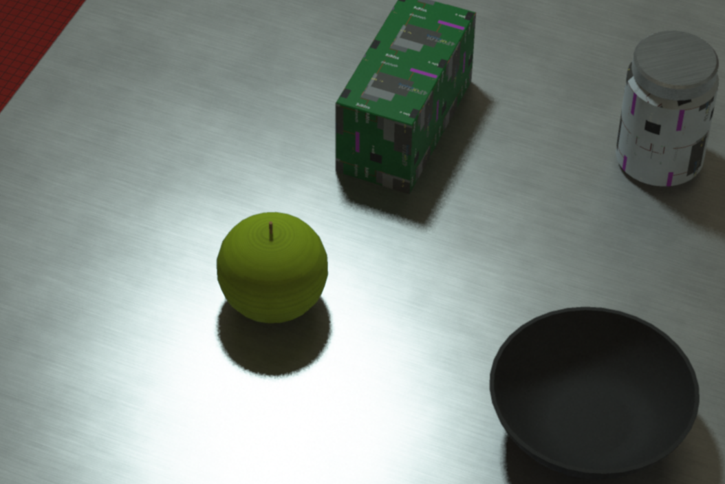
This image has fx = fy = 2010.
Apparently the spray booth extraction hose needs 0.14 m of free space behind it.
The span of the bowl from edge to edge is 0.14 m.
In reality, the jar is 0.07 m wide.
